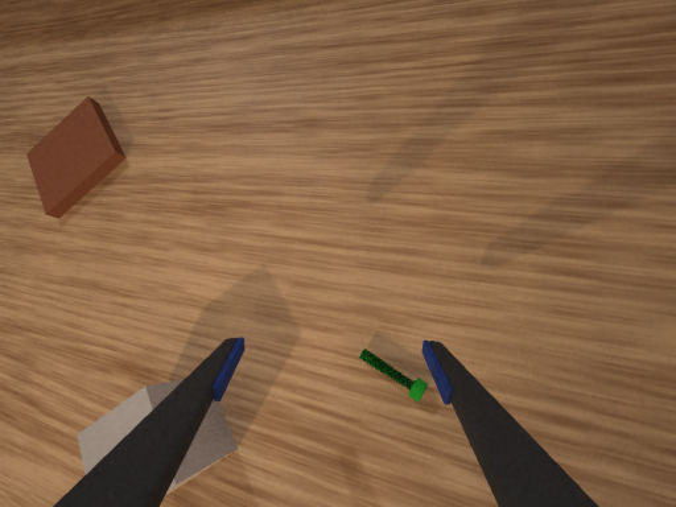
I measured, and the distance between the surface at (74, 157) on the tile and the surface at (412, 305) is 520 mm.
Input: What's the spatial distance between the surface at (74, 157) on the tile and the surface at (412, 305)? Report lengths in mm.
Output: 520 mm.
